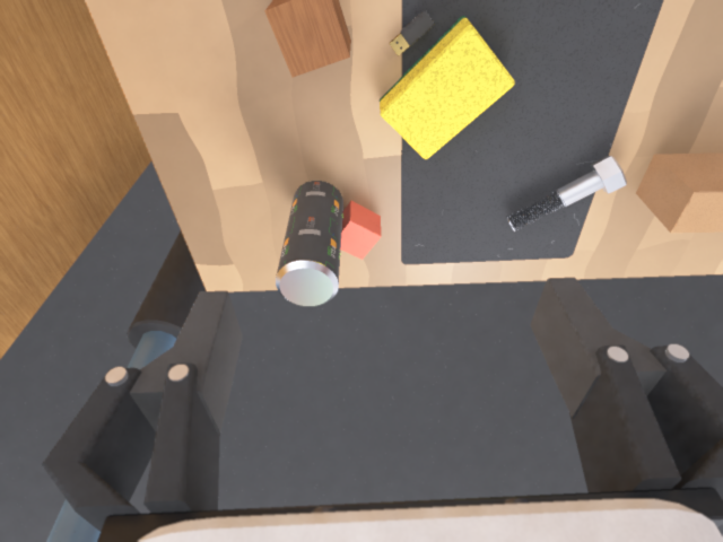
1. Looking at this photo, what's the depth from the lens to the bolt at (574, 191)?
About 422 millimeters
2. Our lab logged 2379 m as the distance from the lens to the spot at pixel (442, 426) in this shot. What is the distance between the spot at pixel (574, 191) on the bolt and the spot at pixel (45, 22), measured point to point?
About 723 millimeters
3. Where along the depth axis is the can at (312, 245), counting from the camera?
About 358 millimeters
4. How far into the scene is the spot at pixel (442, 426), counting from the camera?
I think there's been a mix-up: it looks like 2379 millimeters, not 2379 m.
